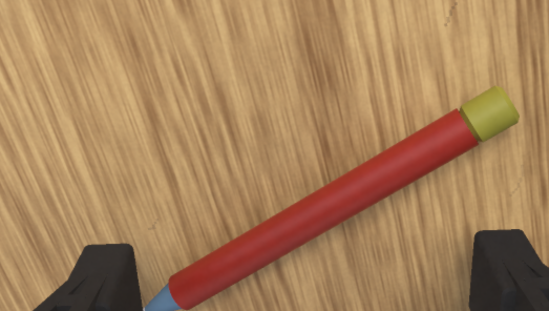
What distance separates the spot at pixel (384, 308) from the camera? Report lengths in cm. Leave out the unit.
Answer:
16.6
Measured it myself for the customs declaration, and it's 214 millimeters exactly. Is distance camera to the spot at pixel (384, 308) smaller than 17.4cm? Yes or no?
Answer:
No
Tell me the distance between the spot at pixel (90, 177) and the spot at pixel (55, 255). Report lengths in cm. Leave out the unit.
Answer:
3.1
